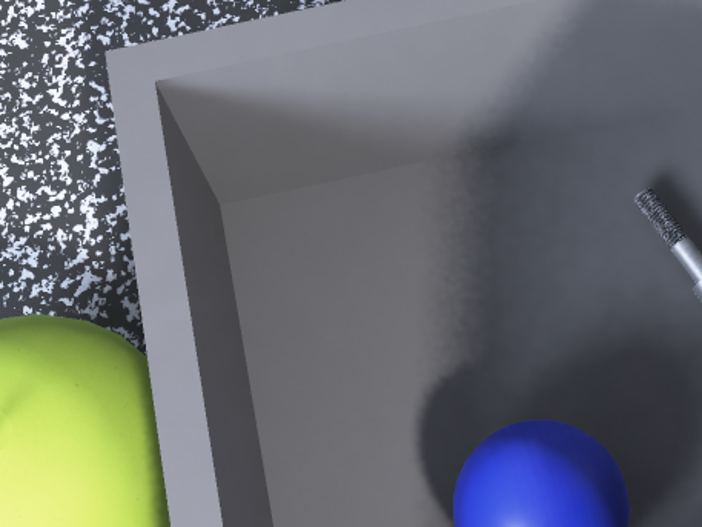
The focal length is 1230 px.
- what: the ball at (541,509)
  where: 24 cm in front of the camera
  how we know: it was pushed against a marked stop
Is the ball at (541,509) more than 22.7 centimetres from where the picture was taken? yes
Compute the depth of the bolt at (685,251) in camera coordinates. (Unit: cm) The depth is 28.6 centimetres.
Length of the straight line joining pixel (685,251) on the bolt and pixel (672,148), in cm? I get 3 centimetres.
